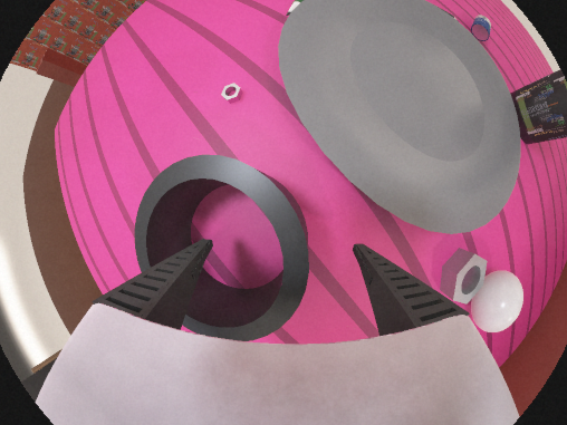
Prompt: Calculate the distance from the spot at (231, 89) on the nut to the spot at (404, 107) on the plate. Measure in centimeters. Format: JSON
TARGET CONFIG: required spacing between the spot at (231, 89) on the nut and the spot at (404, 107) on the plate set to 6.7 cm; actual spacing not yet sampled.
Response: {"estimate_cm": 12.5}

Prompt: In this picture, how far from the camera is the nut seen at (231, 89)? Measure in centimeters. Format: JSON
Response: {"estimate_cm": 11.9}

